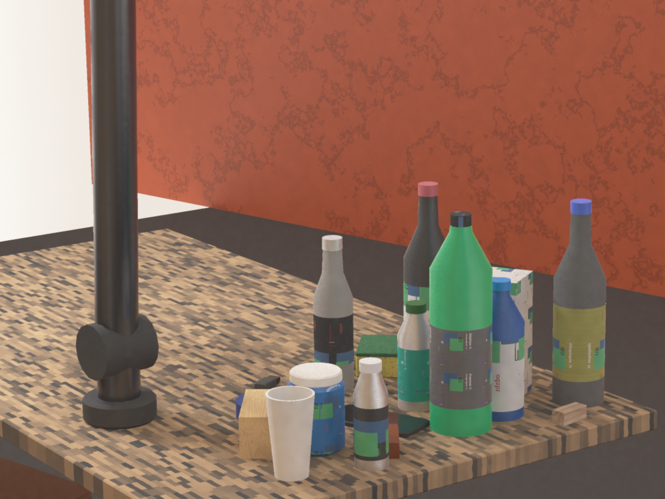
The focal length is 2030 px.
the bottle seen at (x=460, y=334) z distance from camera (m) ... 2.81
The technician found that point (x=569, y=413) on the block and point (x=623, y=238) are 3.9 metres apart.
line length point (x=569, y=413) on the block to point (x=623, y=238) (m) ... 3.9
